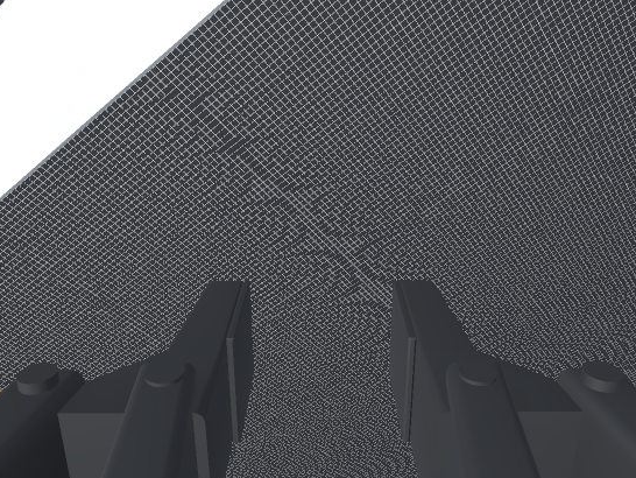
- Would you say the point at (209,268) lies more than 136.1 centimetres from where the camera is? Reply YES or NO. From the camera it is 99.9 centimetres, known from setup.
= NO
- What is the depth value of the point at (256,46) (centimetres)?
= 78.7
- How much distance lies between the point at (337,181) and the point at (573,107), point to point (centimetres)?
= 37.9
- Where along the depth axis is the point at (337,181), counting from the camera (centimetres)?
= 92.7
